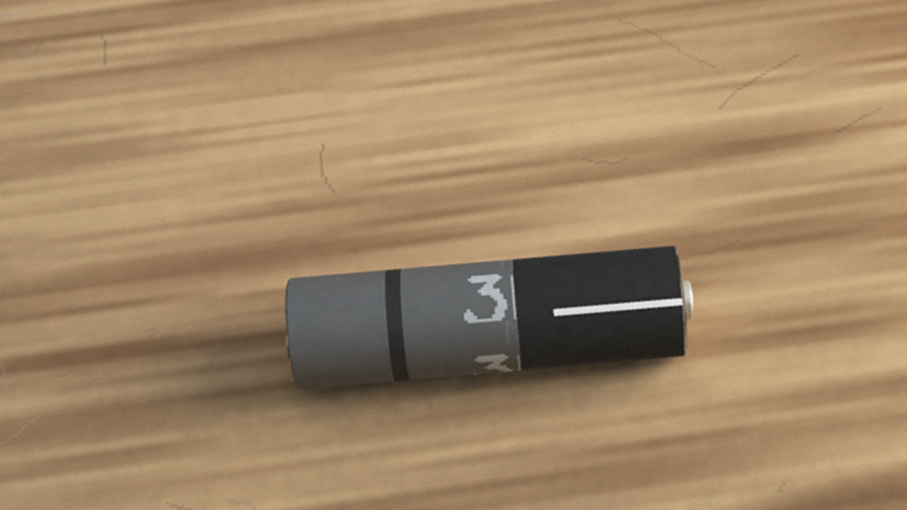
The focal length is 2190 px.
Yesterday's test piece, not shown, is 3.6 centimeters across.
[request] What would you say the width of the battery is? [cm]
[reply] 1.4 centimeters.
